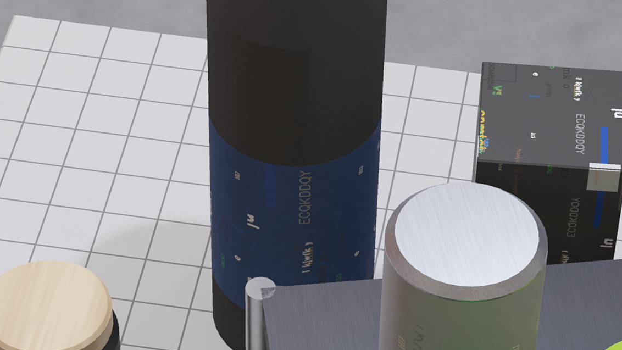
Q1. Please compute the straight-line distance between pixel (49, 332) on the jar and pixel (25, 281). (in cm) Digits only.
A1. 3.5

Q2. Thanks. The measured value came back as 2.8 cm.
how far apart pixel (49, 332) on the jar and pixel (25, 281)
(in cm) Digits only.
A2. 2.8

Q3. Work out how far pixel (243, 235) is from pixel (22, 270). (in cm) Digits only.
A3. 10.5

